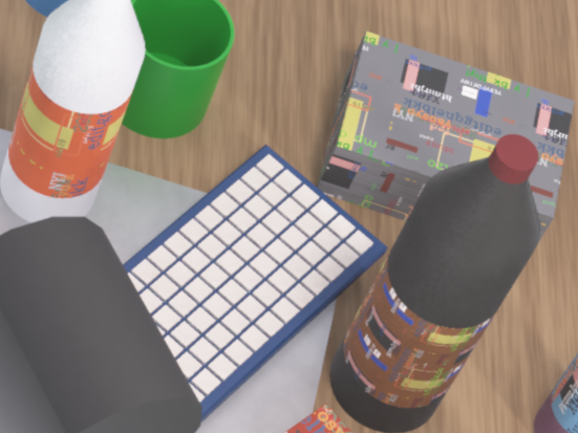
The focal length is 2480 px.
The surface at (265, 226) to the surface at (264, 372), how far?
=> About 0.13 m.
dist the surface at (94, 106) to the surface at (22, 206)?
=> About 0.15 m.
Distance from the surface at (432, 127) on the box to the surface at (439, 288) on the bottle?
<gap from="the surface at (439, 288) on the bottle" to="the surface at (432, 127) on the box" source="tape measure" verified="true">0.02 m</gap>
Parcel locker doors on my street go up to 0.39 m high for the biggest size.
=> It looks closer to 0.28 m, so I'd double-check that 0.02 m.
